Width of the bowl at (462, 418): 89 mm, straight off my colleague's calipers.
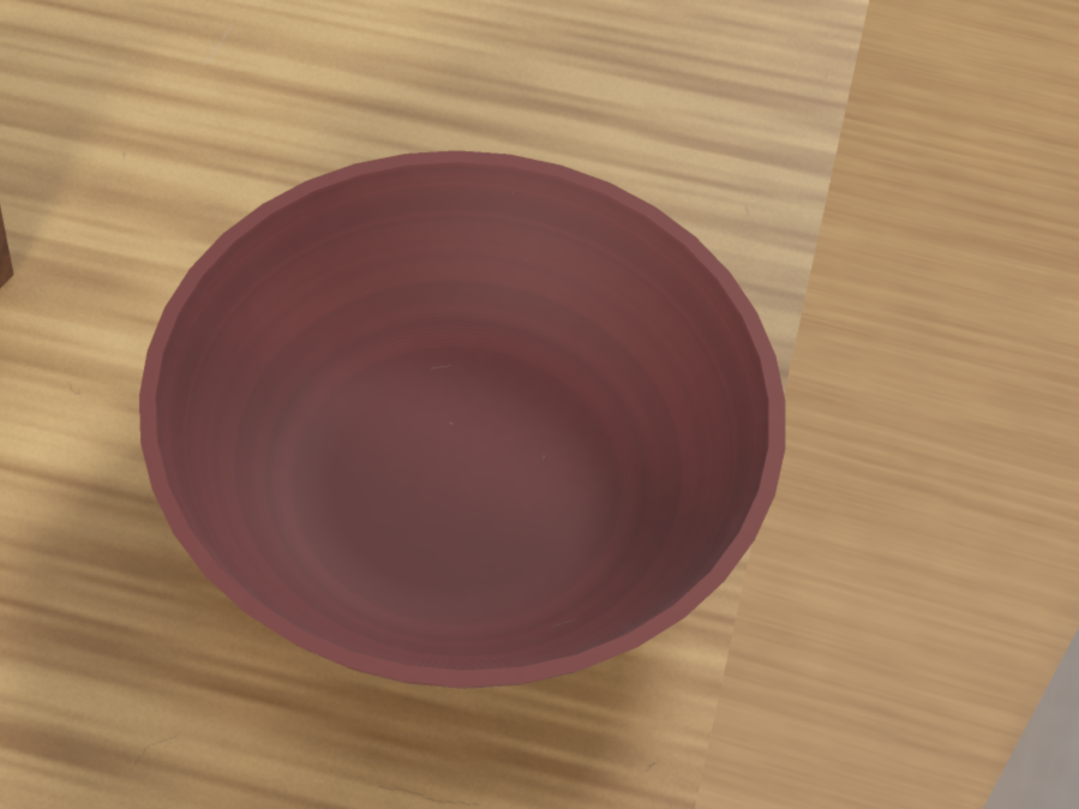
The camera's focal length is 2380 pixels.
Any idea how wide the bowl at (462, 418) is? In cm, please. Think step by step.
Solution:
Actual span = 8.9 cm (your figure)
There's nothing to calculate: the width is 8.9 cm.
